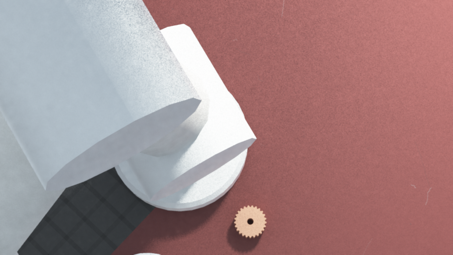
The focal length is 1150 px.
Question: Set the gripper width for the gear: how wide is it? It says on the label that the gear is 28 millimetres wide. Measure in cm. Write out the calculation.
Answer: Actual span = 2.8 cm, as given
So the width is 2.8 cm.
